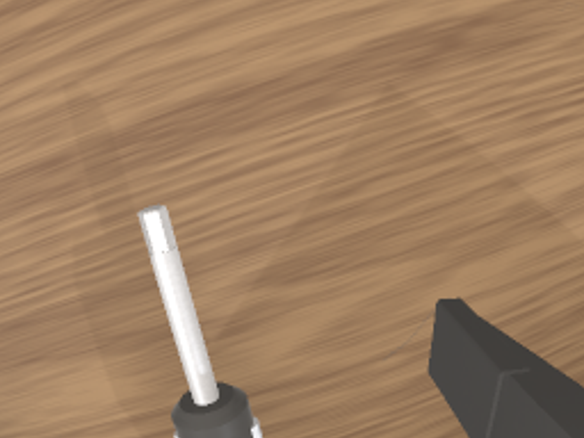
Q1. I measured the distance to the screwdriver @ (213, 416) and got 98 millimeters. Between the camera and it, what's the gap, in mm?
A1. 98

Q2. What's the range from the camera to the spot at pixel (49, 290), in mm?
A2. 102

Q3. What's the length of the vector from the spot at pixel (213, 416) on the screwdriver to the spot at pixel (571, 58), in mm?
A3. 101

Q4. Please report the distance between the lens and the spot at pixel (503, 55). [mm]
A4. 104

